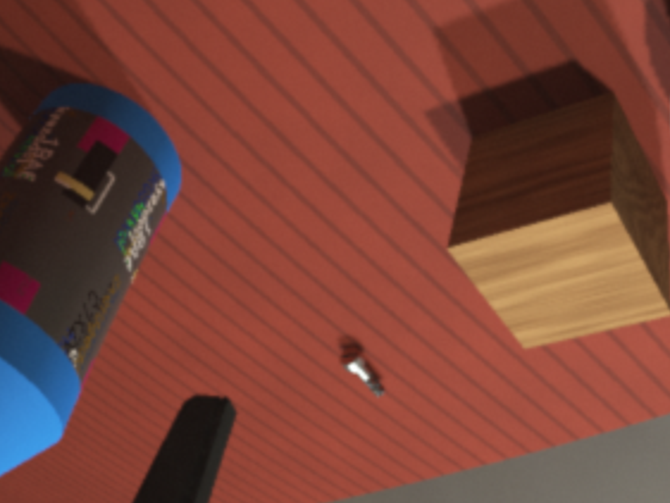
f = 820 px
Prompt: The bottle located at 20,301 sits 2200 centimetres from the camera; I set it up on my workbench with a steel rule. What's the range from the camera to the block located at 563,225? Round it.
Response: ~23 centimetres.

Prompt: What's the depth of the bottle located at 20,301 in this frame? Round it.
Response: About 25 centimetres, going by the photo. Is 2200 centimetres a typo?

